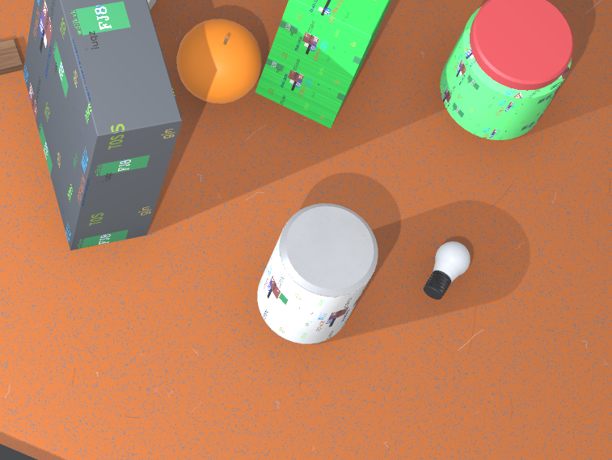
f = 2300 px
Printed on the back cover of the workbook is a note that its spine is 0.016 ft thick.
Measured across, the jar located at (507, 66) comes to 0.3 ft.
